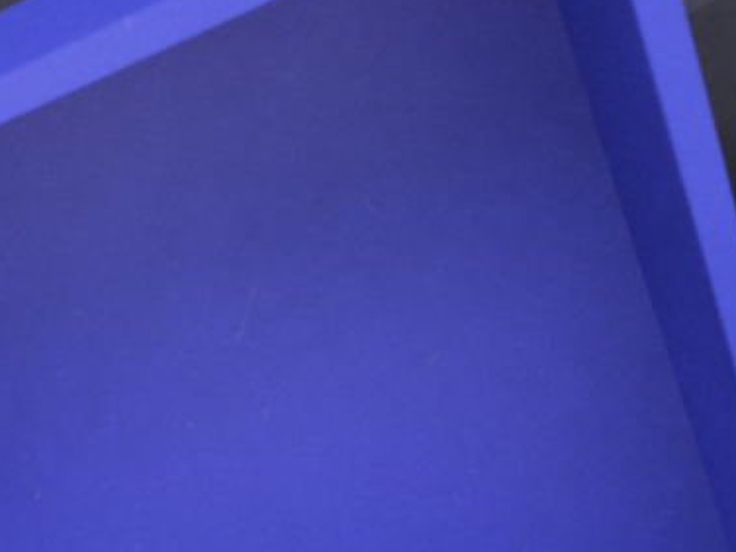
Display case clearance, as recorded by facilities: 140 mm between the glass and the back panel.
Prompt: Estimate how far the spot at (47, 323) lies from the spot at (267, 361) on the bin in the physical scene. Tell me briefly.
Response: Roughly 50 mm.

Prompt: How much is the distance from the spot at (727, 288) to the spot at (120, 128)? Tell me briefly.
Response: Straight line: 124 mm.

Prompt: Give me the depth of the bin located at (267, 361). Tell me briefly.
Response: Maybe 225 mm.

